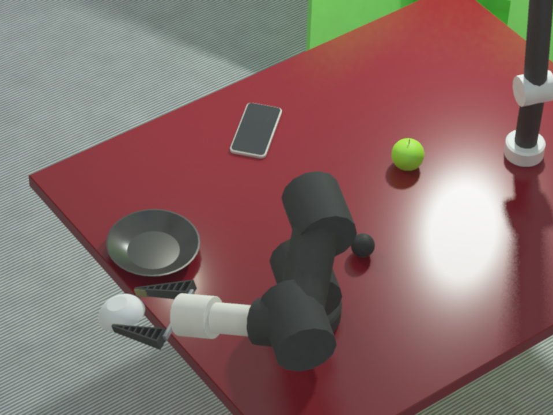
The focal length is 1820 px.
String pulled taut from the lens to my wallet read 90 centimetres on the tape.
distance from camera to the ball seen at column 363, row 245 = 318 centimetres
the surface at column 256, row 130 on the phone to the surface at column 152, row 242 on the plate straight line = 35 centimetres
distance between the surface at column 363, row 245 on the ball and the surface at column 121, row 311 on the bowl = 47 centimetres
